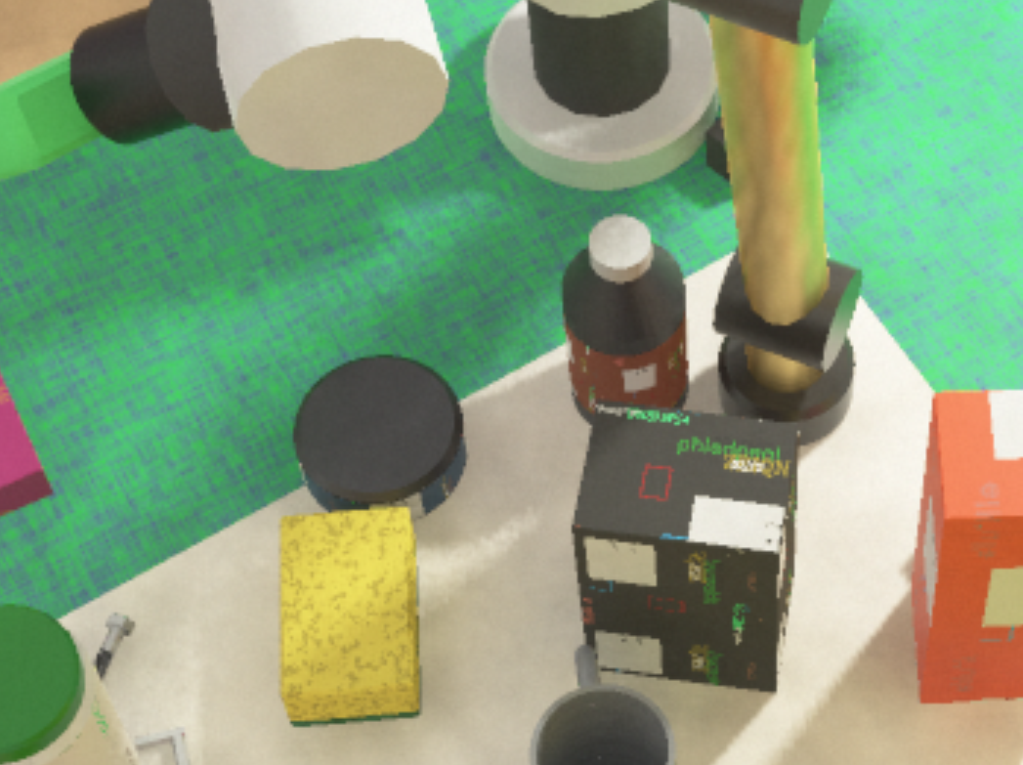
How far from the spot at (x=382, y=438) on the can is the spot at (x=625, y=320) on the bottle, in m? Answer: About 0.15 metres
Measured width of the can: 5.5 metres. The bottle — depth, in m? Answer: About 1.38 metres
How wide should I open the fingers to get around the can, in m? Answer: About 0.09 metres, going by the photo. Is 5.5 metres a typo?
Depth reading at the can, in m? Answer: About 1.42 metres
